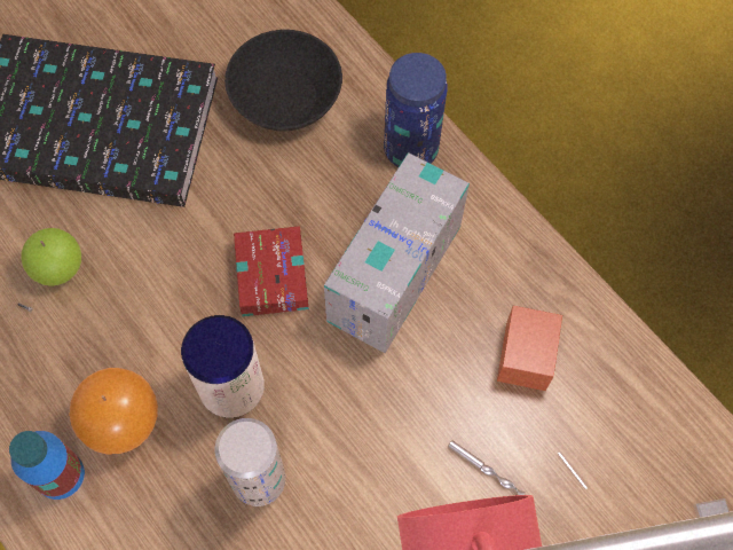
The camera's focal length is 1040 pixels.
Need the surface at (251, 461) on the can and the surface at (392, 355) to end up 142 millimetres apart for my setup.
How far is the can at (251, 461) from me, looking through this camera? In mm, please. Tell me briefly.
I'd estimate 889 millimetres.
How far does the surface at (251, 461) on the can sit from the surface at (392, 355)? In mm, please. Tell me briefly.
Somewhere around 231 millimetres.
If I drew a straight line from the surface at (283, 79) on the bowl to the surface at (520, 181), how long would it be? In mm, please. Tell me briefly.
~785 millimetres
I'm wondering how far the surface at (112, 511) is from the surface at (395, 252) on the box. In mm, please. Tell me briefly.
My estimate is 370 millimetres.
